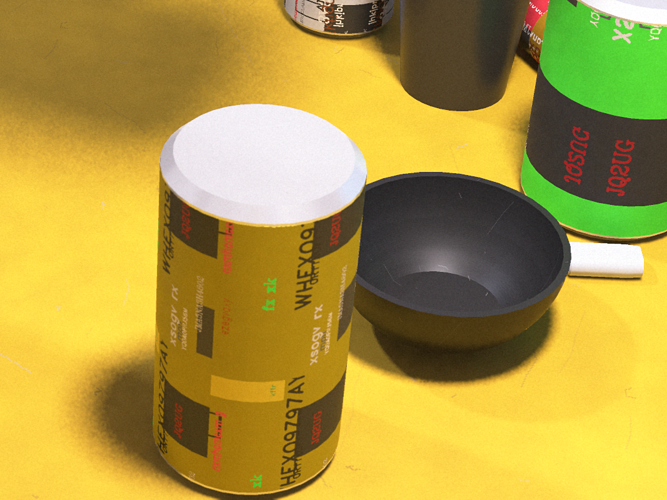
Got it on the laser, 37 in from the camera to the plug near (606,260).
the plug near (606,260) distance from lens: 37 in
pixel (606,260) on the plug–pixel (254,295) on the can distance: 10.5 in
